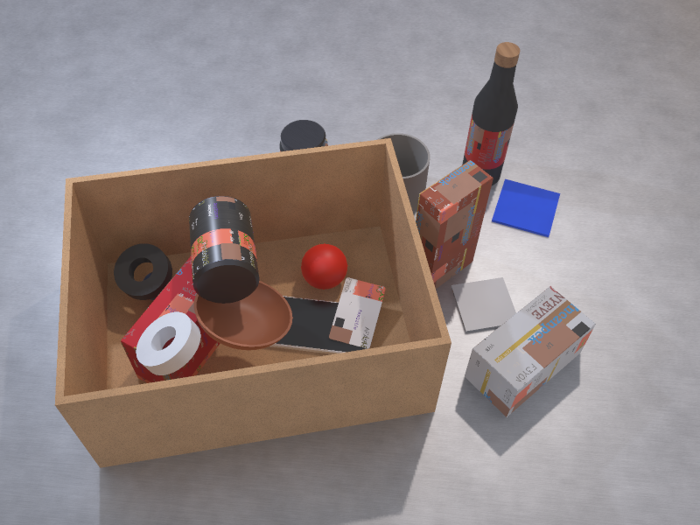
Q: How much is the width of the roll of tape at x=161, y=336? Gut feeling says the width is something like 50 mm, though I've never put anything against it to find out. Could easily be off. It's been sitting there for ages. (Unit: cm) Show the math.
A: Depth: about 81.9 cm
Edge pixels: (145, 366), (192, 320)
Apparent size = sqrt((192 - 145)^2 + (366 - 320)^2) = 66 px
Focal length: about 750 px
Real size = depth * apparent size / focal length = 81.9 * 66 / 750 = 7.2 cm
